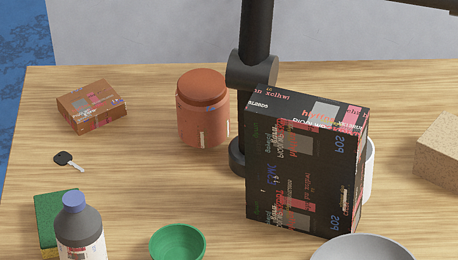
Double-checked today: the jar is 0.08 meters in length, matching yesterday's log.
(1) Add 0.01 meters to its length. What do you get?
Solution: 0.09 meters.
